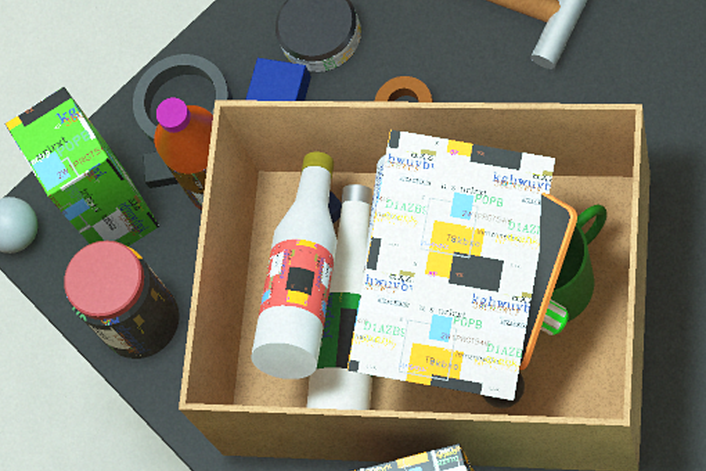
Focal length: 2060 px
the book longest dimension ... 22 cm.
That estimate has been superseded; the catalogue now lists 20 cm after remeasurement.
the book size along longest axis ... 20 cm.
